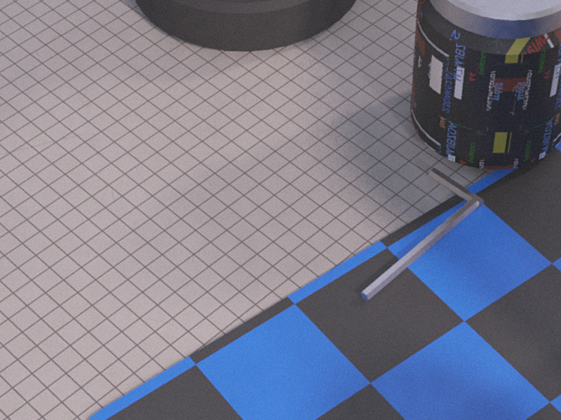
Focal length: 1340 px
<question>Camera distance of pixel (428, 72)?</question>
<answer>25.6 in</answer>
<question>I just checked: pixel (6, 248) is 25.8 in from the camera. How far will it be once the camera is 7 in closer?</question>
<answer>18.8 in</answer>
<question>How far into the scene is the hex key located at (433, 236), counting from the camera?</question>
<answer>25.4 in</answer>
